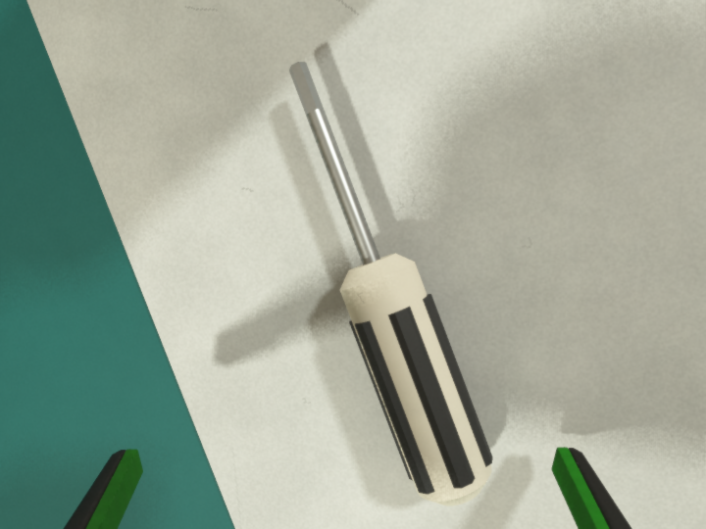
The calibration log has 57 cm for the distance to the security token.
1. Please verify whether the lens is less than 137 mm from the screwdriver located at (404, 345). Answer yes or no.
Yes
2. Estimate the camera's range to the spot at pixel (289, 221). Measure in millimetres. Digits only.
113
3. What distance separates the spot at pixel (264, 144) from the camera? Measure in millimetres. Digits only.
112
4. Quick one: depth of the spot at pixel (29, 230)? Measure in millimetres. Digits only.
129
